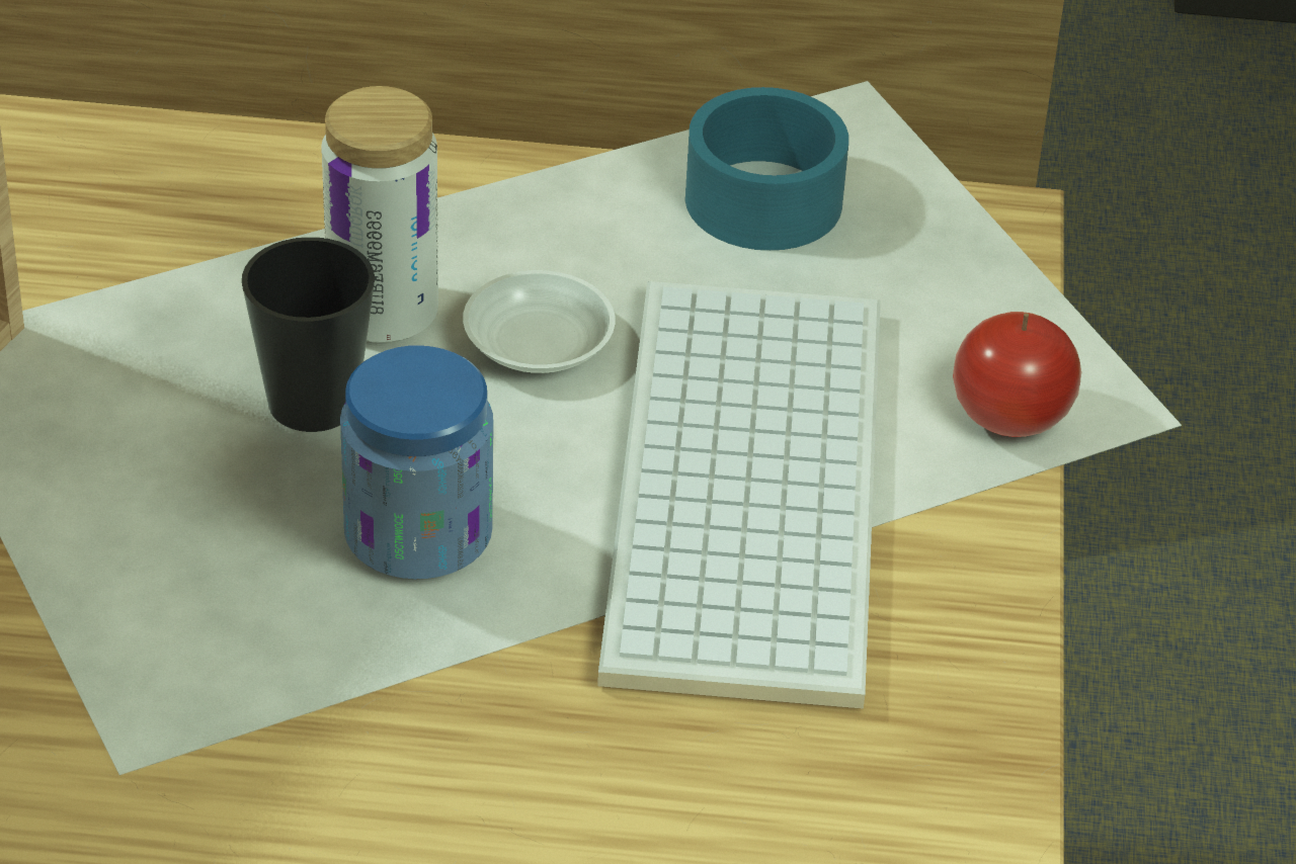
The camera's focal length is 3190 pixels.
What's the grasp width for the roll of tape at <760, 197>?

9 cm

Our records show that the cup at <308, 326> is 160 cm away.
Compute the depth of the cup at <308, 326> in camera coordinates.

160 cm

